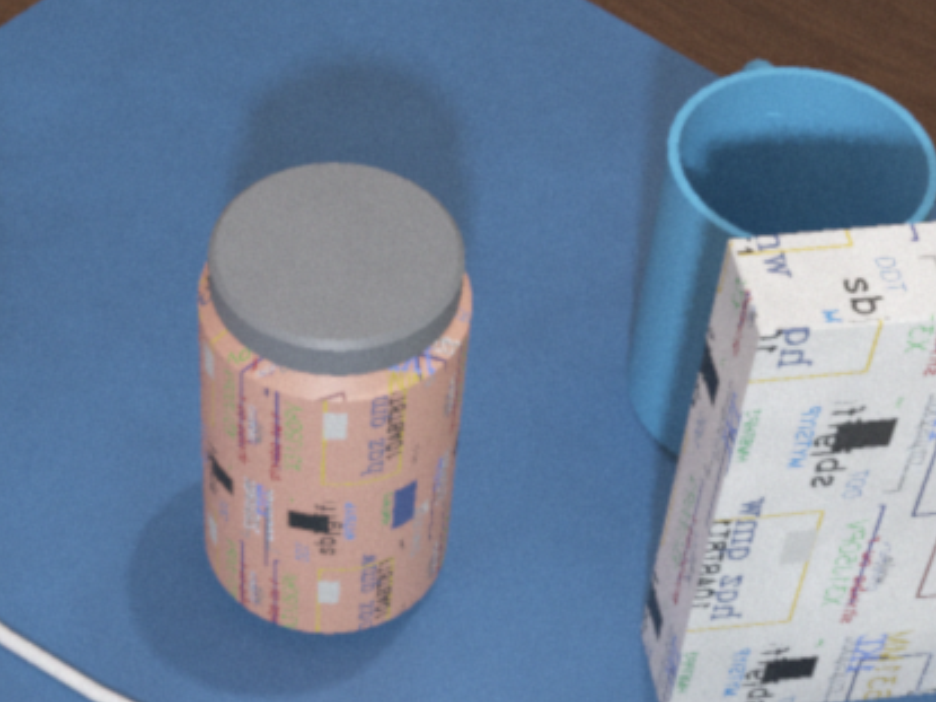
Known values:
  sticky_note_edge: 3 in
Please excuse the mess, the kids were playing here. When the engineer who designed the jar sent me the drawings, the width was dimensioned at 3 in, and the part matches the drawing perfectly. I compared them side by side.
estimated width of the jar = 3 in
